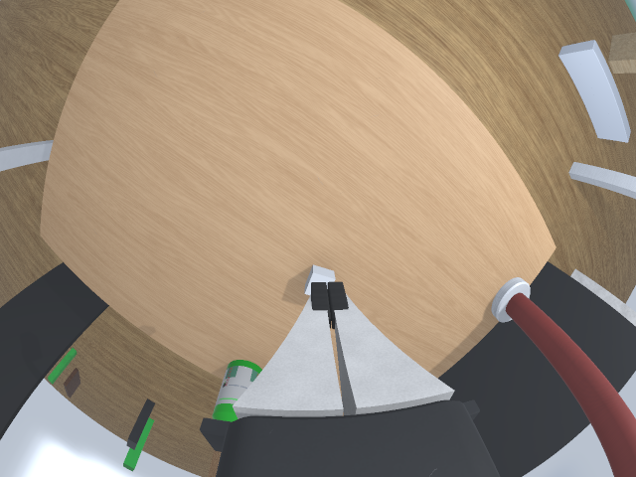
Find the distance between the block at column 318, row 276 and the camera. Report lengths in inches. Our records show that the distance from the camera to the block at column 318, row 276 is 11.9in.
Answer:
11.9in.
